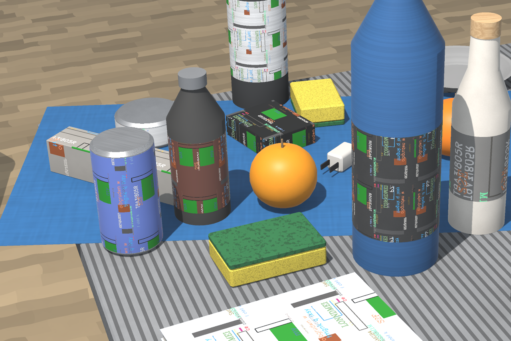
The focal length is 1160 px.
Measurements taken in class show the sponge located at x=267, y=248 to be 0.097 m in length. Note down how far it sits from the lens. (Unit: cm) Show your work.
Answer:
True size ≈ 9.7 cm (from the question)
Endpoints: (214, 261), (322, 236)
Size in the image = sqrt((322 - 214)^2 + (261 - 236)^2) = 111 px
Depth = focal length * true size / size in the image = 1160 * 9.7 / 111 = 101.4 cm
